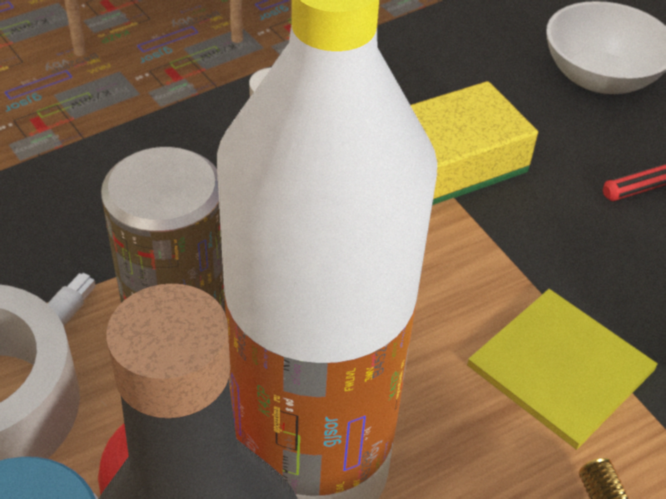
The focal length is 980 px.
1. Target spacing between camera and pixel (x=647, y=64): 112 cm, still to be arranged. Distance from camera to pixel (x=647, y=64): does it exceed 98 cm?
nope
